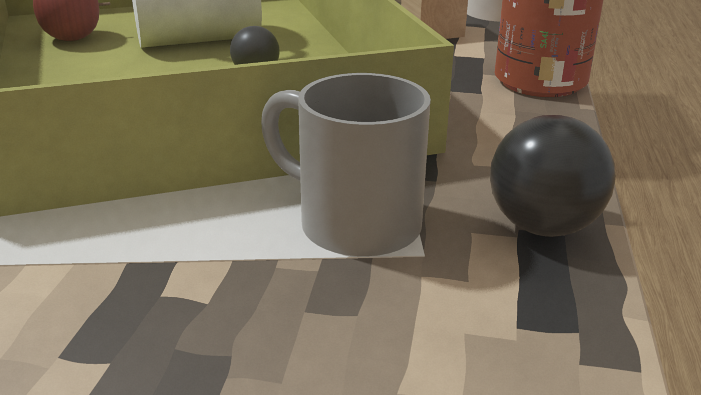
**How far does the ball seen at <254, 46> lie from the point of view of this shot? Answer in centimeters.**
60 centimetres

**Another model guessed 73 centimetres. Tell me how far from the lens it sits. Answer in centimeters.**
60 centimetres

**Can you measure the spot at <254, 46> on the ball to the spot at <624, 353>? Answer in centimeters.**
37.4 centimetres

